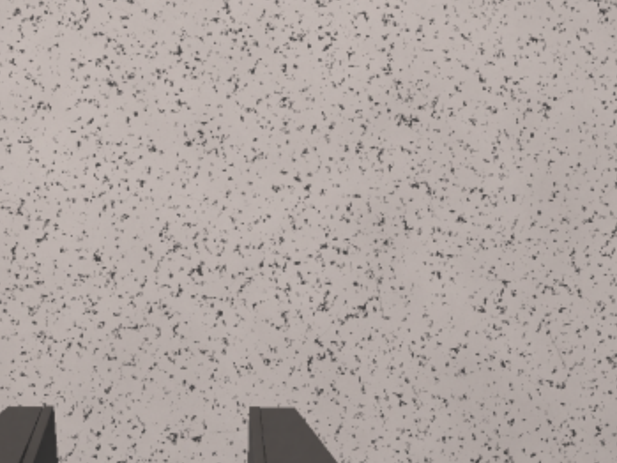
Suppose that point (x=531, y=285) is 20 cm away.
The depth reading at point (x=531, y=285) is 20 cm.
